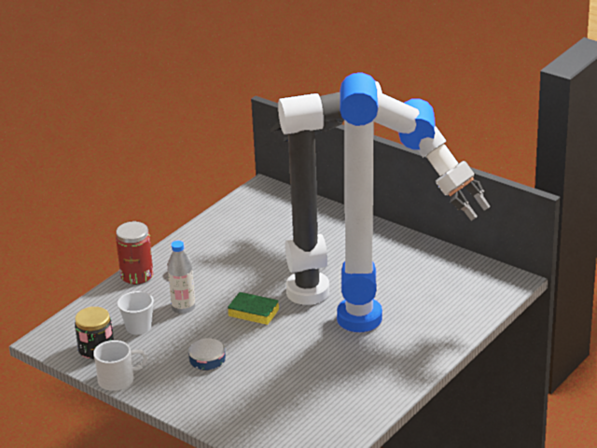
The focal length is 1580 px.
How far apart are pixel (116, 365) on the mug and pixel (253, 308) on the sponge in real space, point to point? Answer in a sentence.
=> Pixel (116, 365) on the mug and pixel (253, 308) on the sponge are 0.4 metres apart.
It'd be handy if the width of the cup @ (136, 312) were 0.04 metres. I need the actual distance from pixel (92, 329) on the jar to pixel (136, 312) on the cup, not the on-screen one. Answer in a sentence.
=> Measured in 3D, the distance from pixel (92, 329) on the jar to pixel (136, 312) on the cup is 0.12 metres.
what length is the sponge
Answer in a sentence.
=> The true length of the sponge, not its pixel size, is 0.11 metres.
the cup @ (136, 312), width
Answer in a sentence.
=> The cup @ (136, 312) measures 0.07 metres across.
